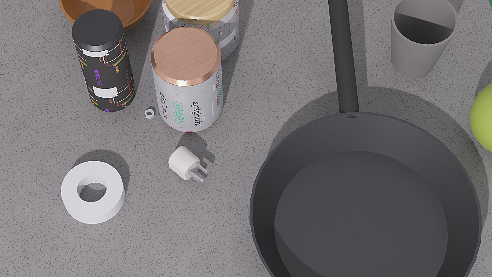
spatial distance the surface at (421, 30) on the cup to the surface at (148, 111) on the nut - 13.1 in
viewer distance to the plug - 39.5 in
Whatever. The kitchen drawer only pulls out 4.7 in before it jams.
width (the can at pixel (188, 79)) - 2.8 in
